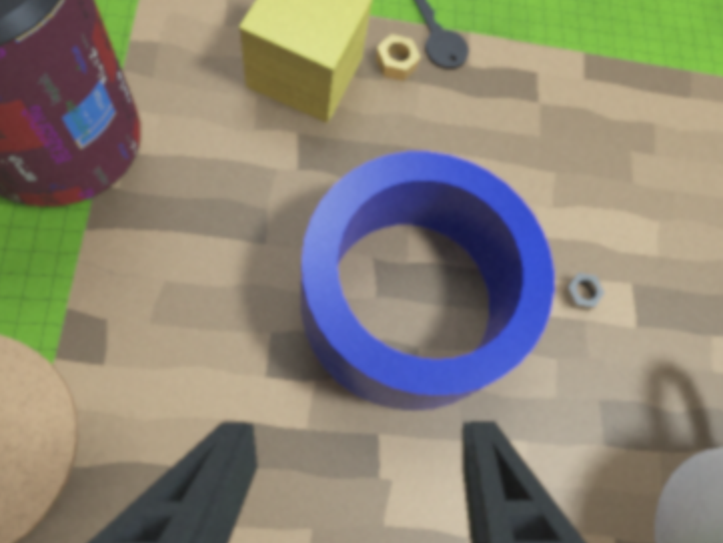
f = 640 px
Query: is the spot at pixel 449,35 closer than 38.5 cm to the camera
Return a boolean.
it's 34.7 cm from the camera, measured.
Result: True
